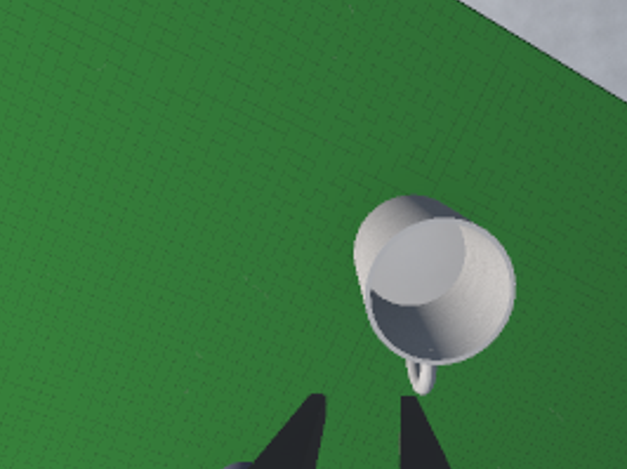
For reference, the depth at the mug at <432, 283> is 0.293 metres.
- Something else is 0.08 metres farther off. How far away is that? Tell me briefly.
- That comes to 0.373 metres.
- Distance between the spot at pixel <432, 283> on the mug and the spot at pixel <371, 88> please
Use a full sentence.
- A straight line from the spot at pixel <432, 283> on the mug to the spot at pixel <371, 88> would be 0.104 metres long.
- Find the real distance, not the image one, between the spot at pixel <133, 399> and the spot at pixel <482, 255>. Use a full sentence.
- From the spot at pixel <133, 399> to the spot at pixel <482, 255> it is 0.199 metres.
